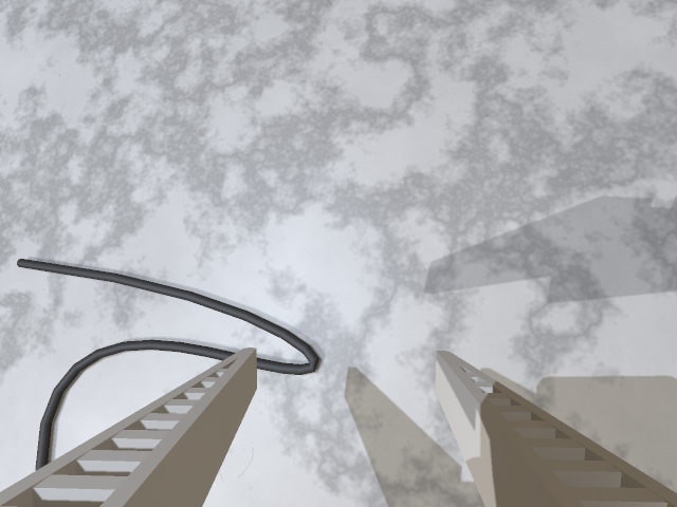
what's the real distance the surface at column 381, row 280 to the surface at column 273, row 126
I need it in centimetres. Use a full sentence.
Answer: The distance from the surface at column 381, row 280 to the surface at column 273, row 126 is 11.4 cm.
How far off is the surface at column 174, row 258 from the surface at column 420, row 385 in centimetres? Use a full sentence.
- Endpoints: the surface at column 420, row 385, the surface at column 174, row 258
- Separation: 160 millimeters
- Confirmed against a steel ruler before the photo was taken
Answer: The segment joining the surface at column 420, row 385 and the surface at column 174, row 258 has a length of 16 cm.
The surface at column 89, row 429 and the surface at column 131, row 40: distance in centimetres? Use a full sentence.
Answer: The straight-line distance between the surface at column 89, row 429 and the surface at column 131, row 40 is 25.5 cm.
